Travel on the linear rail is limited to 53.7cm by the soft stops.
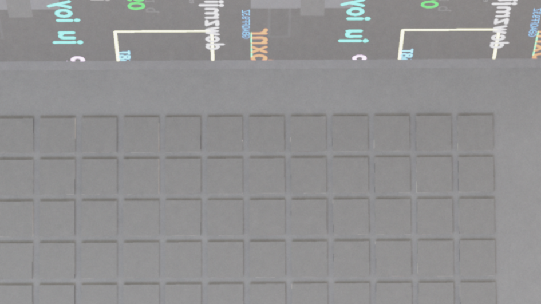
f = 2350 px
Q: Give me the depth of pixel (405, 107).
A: Around 107.2cm
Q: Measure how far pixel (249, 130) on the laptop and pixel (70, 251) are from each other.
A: Around 9.8cm
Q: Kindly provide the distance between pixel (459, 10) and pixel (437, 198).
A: Around 9.3cm
